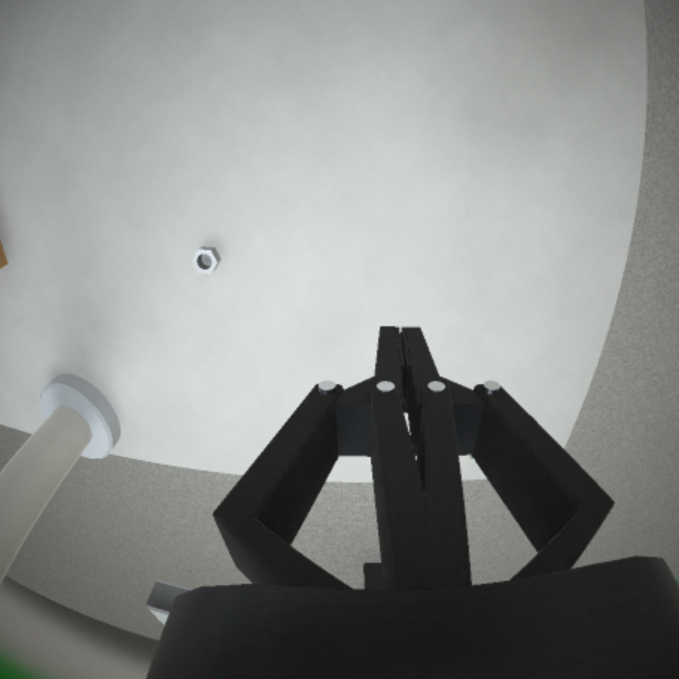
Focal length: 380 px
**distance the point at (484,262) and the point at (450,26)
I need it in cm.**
roughly 15.9 cm

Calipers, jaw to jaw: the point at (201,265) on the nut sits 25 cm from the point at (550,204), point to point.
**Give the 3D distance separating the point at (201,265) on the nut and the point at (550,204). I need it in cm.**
25 cm

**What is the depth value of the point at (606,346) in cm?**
roughly 128.7 cm

